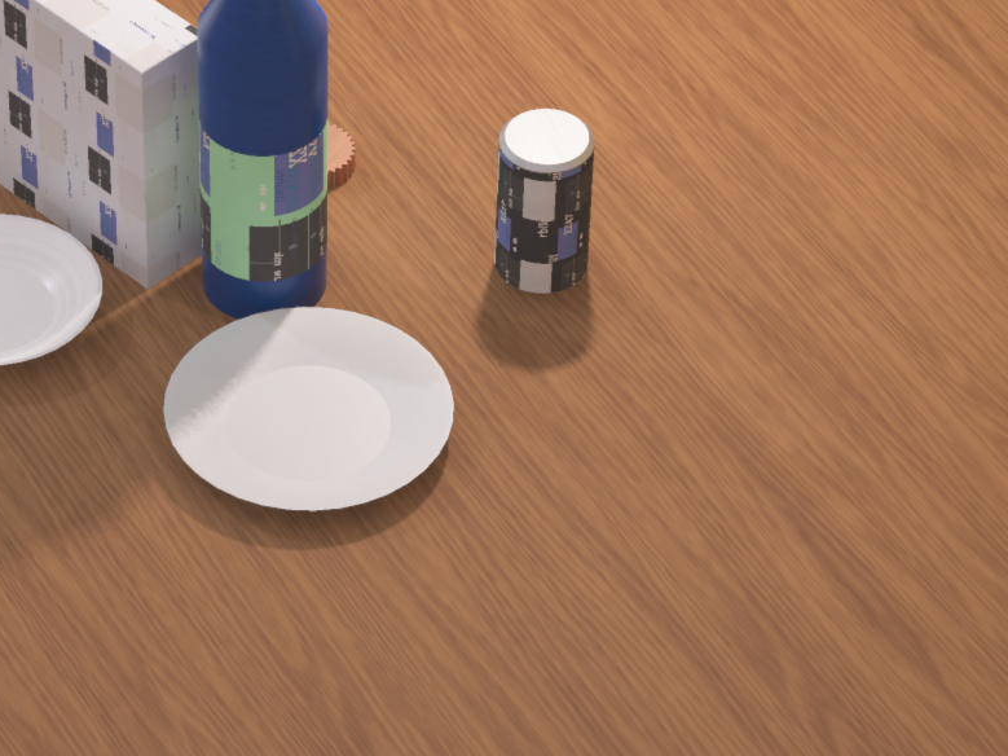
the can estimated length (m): 0.13
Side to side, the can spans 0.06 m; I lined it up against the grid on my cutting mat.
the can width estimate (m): 0.06
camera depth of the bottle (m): 2.95
